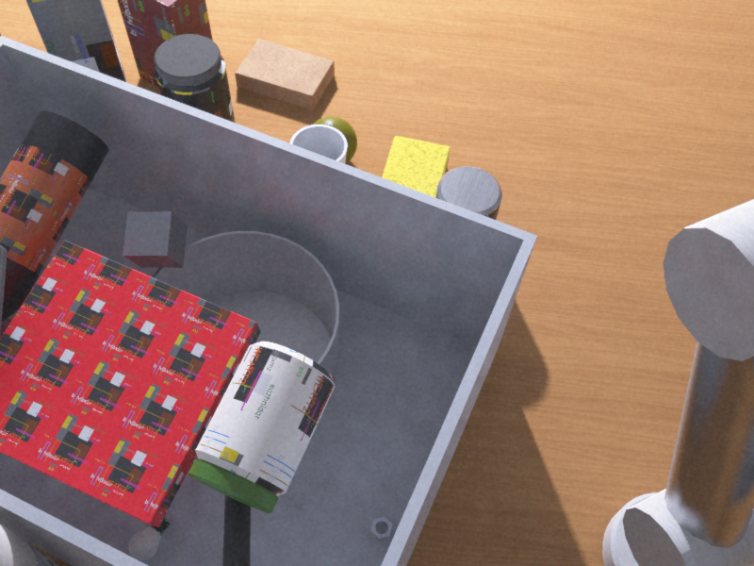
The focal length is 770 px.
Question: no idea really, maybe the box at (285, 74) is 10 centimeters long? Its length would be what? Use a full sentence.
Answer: Along its longest axis, the box at (285, 74) measures 12.4 centimeters.

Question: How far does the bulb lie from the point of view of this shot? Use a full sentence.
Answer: Along the camera's viewing axis, the bulb is 72.7 centimeters out.

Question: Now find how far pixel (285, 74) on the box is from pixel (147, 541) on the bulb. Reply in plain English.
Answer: Straight-line distance, pixel (147, 541) on the bulb to pixel (285, 74) on the box: 64.7 centimeters.

